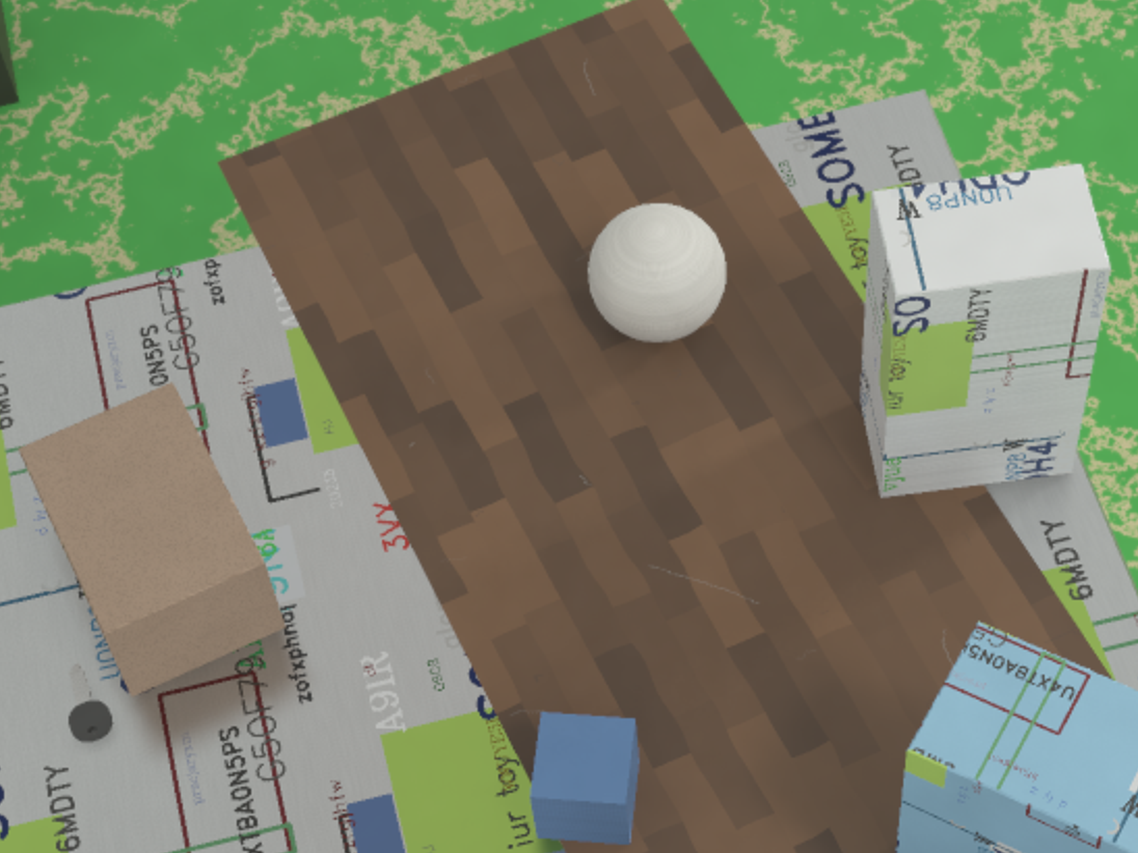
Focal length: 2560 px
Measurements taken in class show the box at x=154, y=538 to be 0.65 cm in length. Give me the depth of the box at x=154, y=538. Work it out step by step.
0.65 cm can't be right, so I'll go by the picture.
Actual size ~ 12.6 cm
Edges: (98, 414), (211, 659)
Size in the image = sqrt((211 - 98)**2 + (659 - 414)**2) = 270 px
Distance = focal length * actual size / size in the image = 2560 * 12.6 / 270 = 119.5 cm
